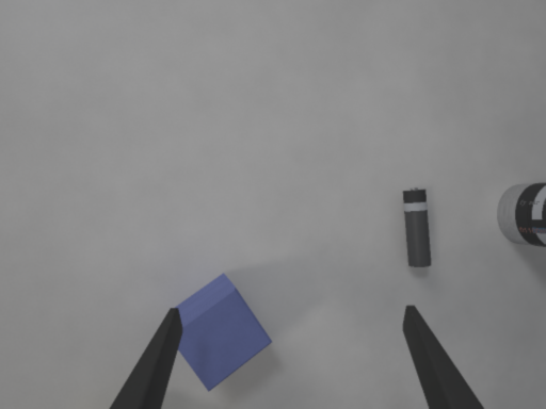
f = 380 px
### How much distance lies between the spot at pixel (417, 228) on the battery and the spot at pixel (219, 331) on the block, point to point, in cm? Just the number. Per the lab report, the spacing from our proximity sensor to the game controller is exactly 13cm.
14

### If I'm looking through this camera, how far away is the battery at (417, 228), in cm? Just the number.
24.3

